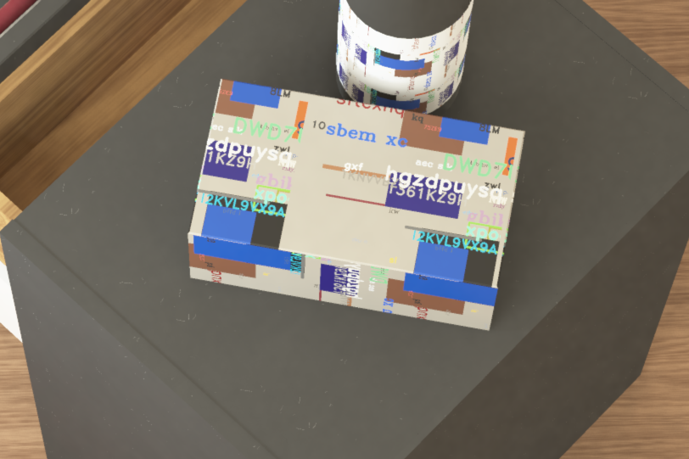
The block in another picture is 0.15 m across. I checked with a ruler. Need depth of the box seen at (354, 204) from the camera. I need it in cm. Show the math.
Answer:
Real span ~ 10.8 cm
Endpoints: (335, 303), (370, 104)
Apparent span = sqrt((370 - 335)**2 + (303 - 104)**2) = 202 px
Focal length ~ 3040 px
Depth = focal length * real span / apparent span = 3040 * 10.8 / 202 = 162.5 cm
